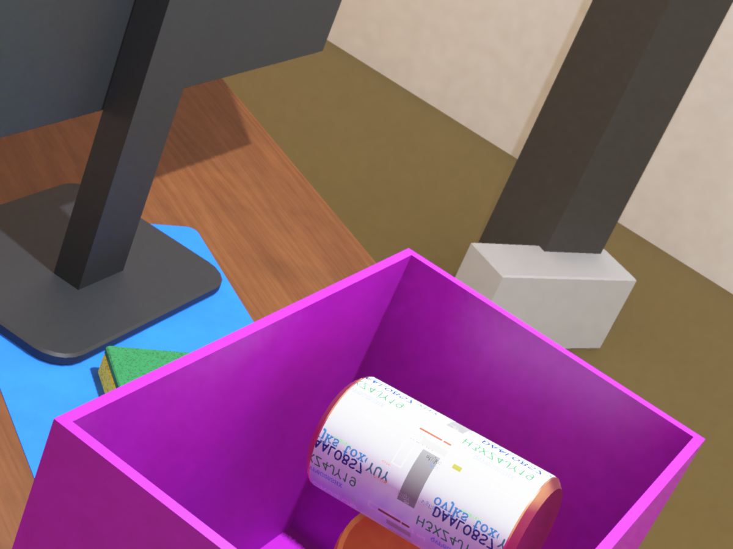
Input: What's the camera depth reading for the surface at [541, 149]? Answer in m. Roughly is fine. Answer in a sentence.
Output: I'd say 3.19 metres.
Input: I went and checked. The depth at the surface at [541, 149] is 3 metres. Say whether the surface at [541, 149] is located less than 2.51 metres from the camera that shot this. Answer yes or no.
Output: No.
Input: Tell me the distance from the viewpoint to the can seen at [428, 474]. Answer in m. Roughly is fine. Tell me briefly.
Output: 0.64 metres.
